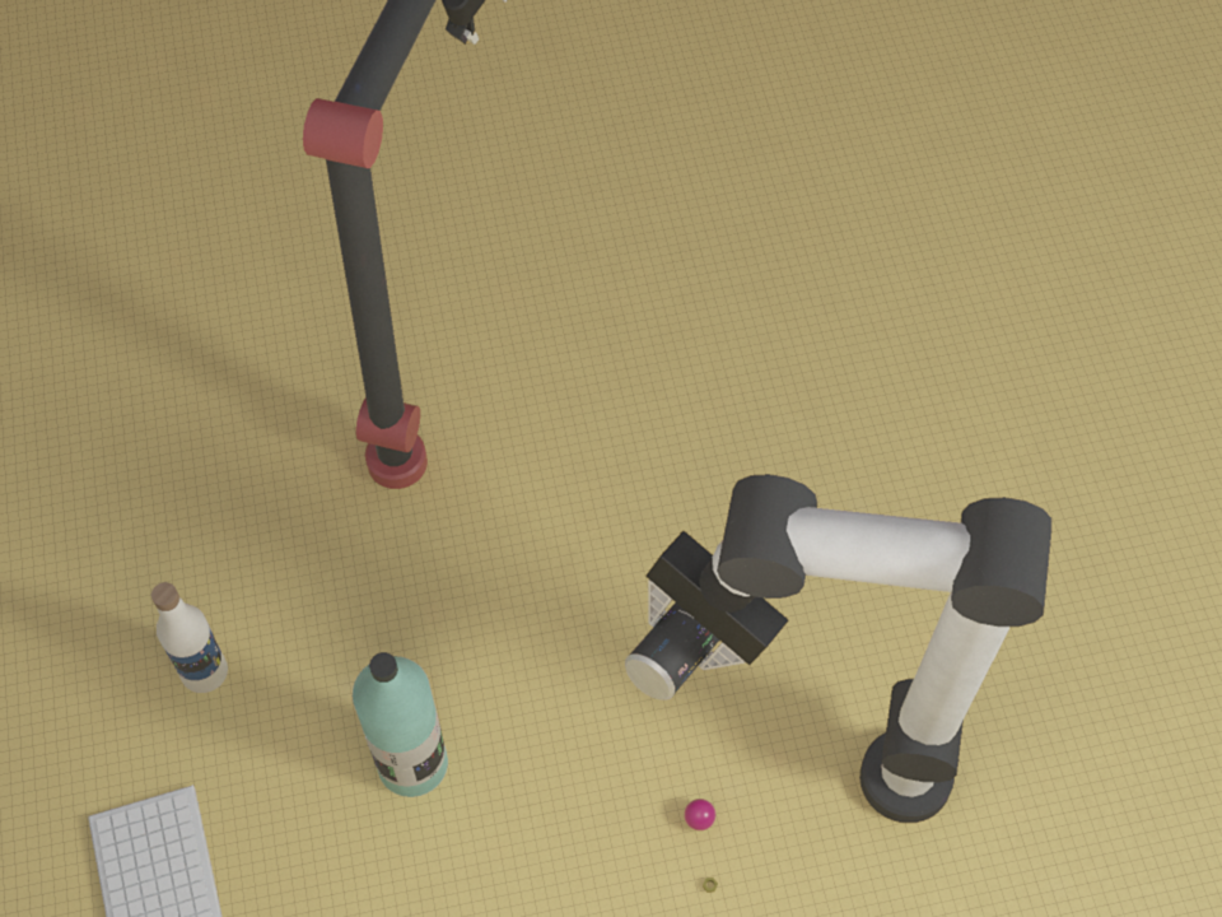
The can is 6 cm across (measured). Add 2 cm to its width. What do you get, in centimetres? 8 cm.
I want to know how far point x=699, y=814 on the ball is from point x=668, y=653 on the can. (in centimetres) Around 28 cm.
